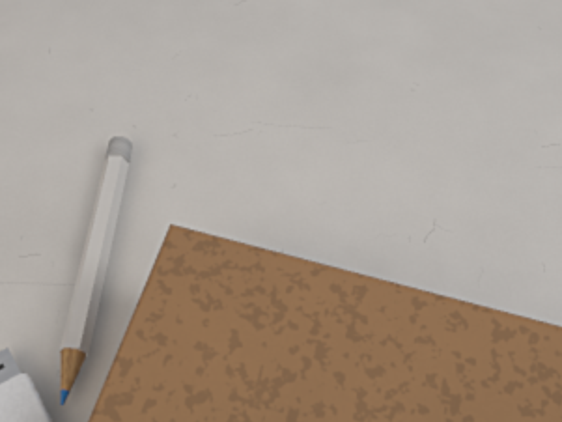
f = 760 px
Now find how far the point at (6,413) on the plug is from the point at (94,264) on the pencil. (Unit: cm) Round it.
5 centimeters
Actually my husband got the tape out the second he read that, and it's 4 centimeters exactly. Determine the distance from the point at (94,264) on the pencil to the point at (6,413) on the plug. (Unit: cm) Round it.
4 centimeters
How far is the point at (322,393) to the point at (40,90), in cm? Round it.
13 centimeters
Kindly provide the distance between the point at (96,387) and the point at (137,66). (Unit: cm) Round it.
10 centimeters
